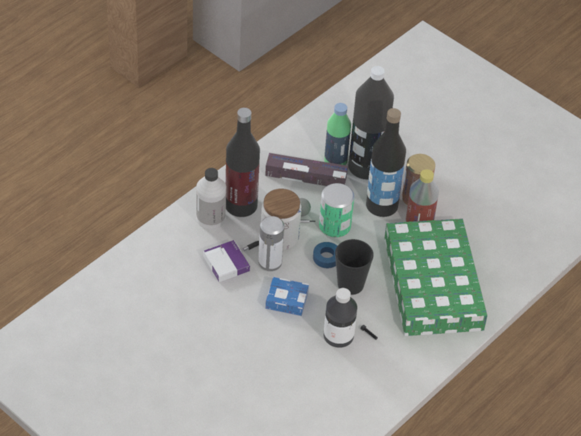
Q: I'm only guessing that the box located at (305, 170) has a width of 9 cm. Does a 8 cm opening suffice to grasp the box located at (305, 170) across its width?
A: Yes
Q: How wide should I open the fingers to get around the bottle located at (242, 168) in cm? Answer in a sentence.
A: The width of the bottle located at (242, 168) is 7 cm.
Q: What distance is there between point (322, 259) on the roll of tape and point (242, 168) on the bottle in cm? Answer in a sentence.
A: The vector from point (322, 259) on the roll of tape to point (242, 168) on the bottle has a length of 27 cm.
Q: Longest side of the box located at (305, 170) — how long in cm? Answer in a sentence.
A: The longest visible dimension of the box located at (305, 170) is 19 cm.
